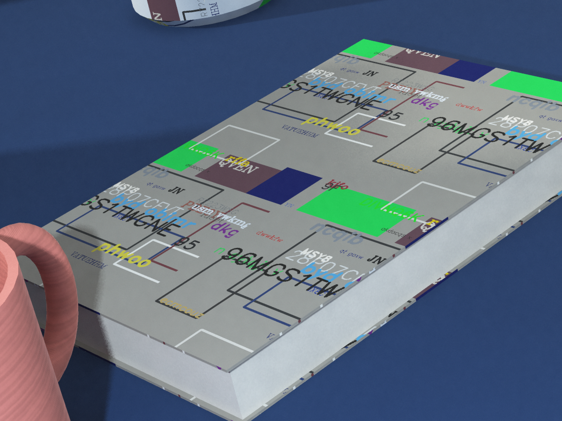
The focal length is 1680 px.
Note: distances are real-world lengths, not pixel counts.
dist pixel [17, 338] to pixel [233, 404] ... 9 cm
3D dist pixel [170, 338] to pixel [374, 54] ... 20 cm
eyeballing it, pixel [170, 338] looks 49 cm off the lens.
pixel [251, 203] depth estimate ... 59 cm
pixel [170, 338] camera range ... 53 cm
